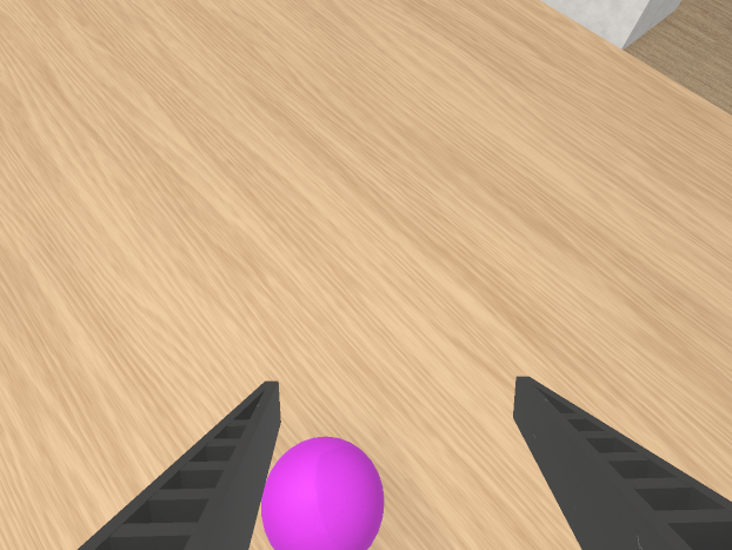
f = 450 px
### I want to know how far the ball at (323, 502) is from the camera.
Approximately 12.9 cm.

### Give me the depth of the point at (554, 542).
The camera is 16 cm from the point at (554, 542).

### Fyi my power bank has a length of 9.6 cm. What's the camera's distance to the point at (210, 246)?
I'd estimate 21.3 cm.

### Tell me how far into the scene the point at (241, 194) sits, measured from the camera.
22.7 cm.

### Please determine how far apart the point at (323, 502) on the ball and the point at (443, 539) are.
It comes to 5.8 cm.

